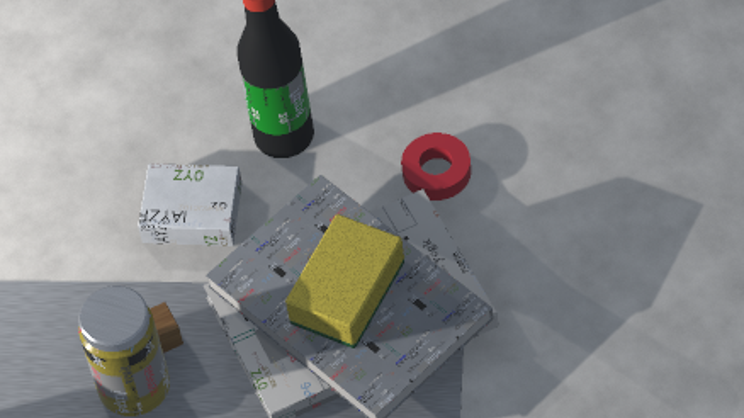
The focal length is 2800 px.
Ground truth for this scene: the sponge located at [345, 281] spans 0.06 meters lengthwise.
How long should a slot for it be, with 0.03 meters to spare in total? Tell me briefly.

It works out to 0.09 meters.

